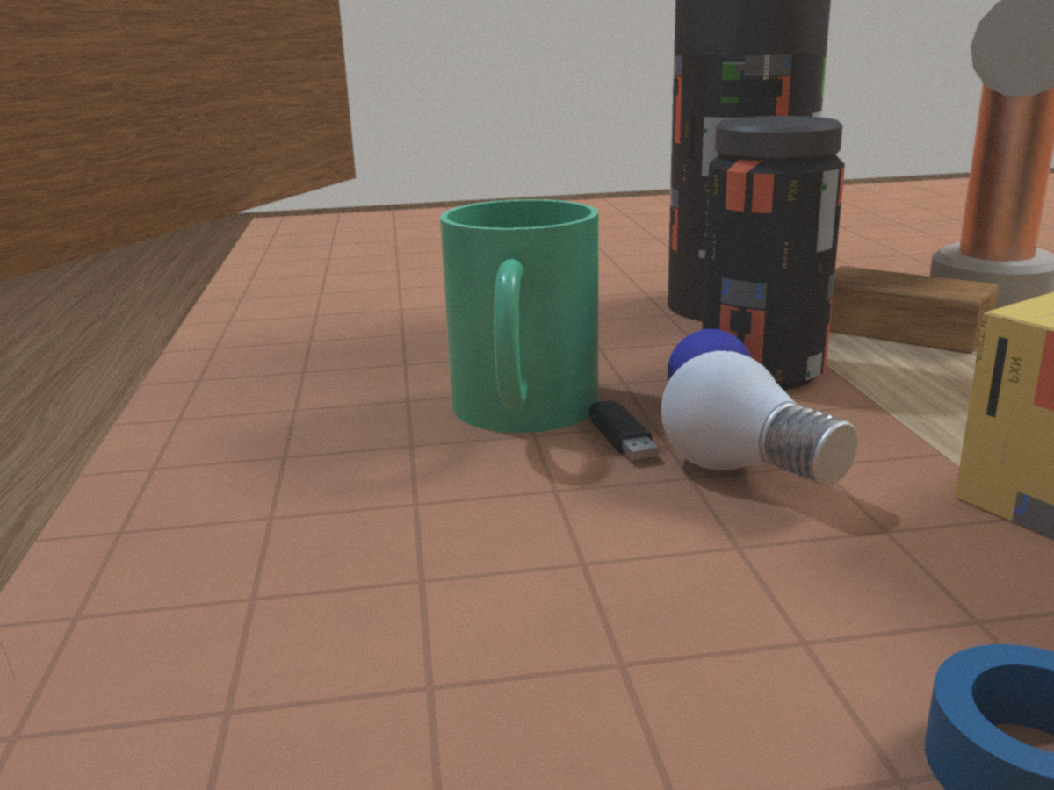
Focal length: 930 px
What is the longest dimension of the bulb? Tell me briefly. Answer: 0.07 m end to end.
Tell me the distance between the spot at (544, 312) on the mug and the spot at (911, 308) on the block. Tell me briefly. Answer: Close to 0.23 m.
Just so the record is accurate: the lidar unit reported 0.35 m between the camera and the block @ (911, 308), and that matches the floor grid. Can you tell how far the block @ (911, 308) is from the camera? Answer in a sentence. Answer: That's 0.35 m.
